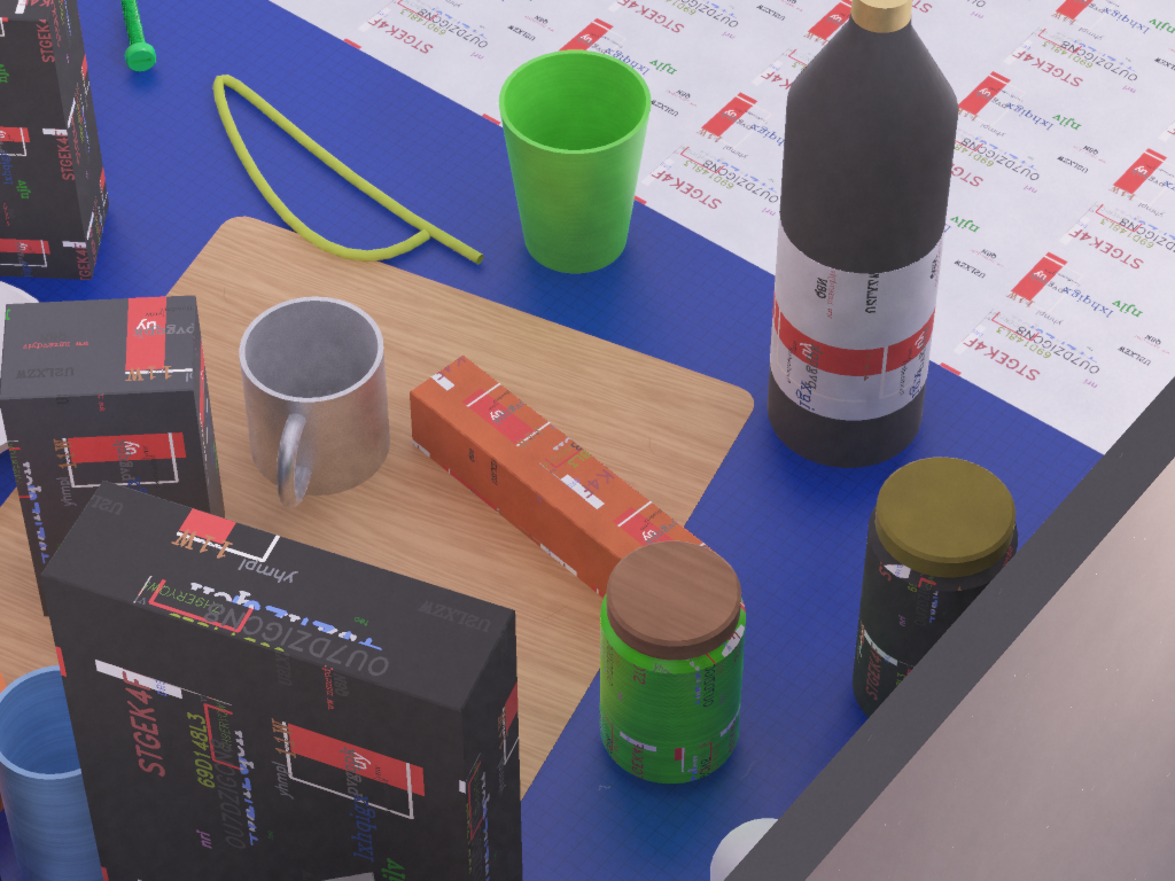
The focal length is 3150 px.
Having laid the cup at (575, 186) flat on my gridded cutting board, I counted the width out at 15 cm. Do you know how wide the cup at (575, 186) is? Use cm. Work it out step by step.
Actual size ≈ 15.0 cm (your figure)
No estimate is needed, so the answer is 15.0 cm.
